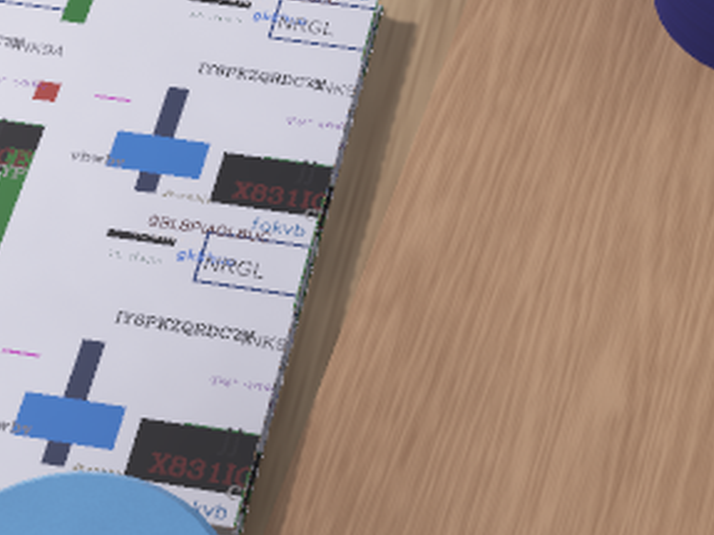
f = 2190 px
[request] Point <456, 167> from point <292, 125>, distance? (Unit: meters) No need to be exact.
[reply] My estimate is 0.05 meters.
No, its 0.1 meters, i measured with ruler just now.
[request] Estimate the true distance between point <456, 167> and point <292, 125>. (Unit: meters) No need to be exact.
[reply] 0.1 meters
